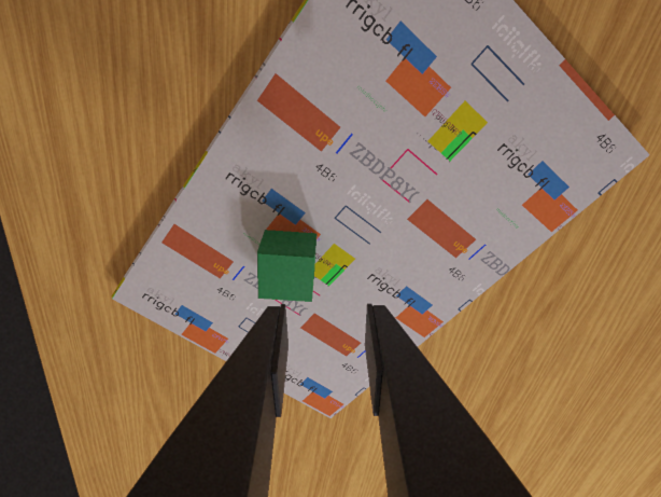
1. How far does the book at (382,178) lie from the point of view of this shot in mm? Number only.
163
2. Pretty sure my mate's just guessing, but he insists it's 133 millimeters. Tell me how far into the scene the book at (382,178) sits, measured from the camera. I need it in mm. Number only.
163
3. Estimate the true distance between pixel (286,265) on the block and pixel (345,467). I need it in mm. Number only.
181
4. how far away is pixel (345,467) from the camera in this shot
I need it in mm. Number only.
271
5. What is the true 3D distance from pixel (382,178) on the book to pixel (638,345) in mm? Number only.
172
